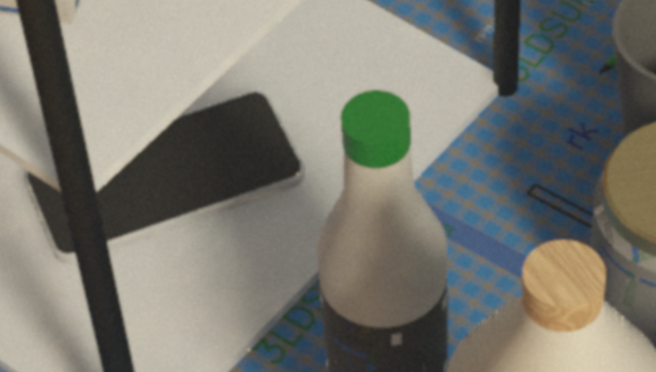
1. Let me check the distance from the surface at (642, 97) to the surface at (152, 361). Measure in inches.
About 11.4 in
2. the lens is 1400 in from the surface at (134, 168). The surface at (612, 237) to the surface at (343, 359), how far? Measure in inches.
About 5.7 in
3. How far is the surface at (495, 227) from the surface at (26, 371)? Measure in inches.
About 10.2 in
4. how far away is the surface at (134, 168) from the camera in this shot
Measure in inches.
1400 in can't be right. It looks like about 48.2 in.
